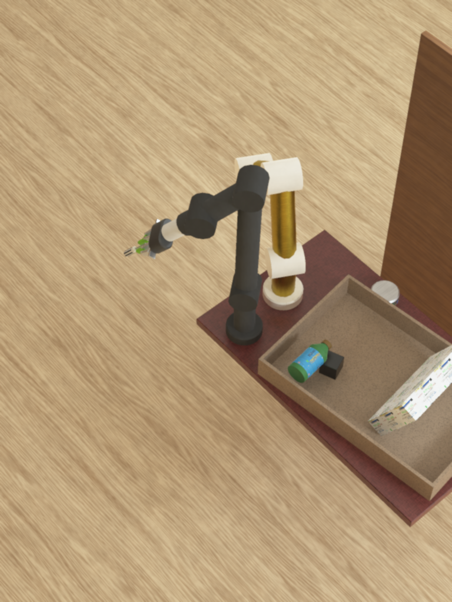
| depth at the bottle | 3.54 metres |
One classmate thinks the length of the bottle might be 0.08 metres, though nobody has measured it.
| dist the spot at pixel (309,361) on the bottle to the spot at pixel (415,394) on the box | 0.33 metres |
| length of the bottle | 0.15 metres |
